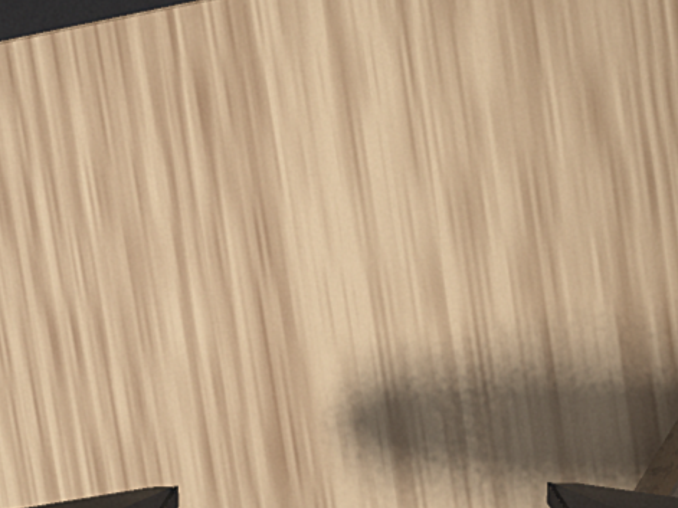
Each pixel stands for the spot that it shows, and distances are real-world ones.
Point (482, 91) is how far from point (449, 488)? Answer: 145 millimetres
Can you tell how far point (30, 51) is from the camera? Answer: 243 millimetres
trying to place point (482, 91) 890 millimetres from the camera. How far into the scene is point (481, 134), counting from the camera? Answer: 218 millimetres
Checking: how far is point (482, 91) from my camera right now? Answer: 217 millimetres
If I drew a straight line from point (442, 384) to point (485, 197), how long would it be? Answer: 70 millimetres
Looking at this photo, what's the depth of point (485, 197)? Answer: 219 millimetres
